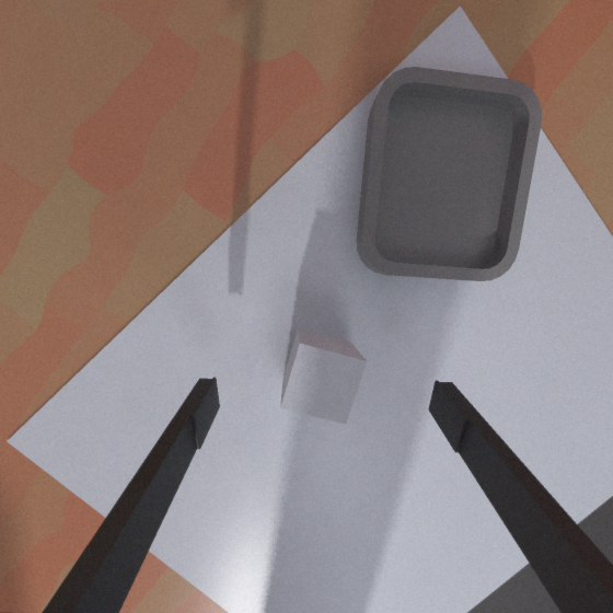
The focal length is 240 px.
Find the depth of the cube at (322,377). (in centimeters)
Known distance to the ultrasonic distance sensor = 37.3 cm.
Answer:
Around 12 cm.
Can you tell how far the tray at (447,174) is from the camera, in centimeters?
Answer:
Around 14.2 cm.
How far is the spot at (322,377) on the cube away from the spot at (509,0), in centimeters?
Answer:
Around 23 cm.
